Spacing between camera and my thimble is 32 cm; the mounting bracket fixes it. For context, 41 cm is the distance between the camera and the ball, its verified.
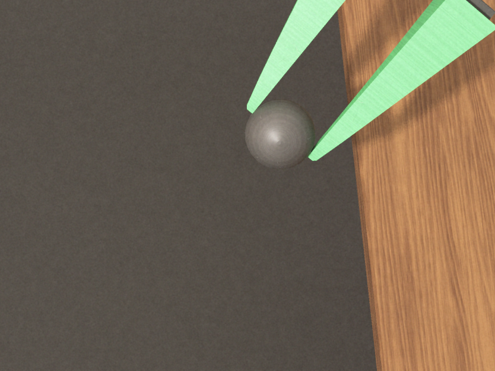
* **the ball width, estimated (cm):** 3.9
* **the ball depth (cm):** 41
